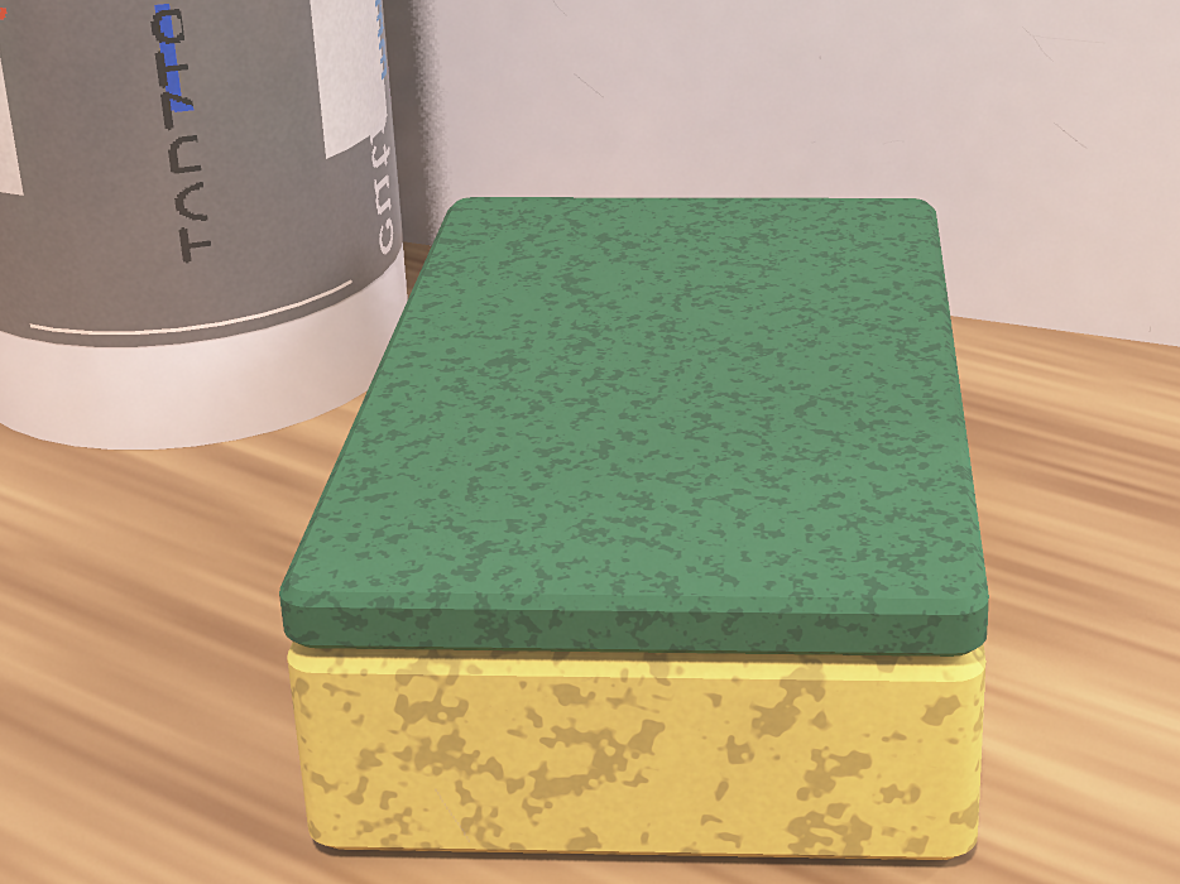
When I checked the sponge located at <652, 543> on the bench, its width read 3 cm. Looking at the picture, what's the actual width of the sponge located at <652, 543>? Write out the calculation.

True size ~ 3.0 cm (as stated)
Answer: 3.0 cm
